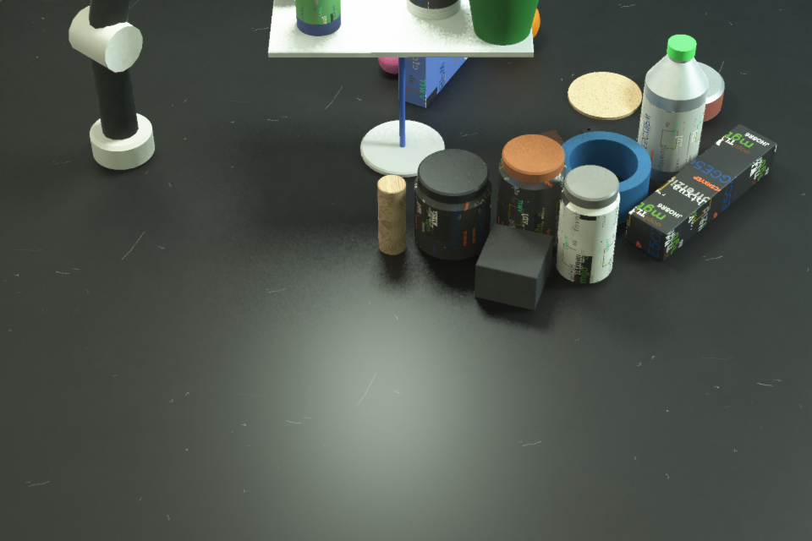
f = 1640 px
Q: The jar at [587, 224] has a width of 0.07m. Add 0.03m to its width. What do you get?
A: 0.1m
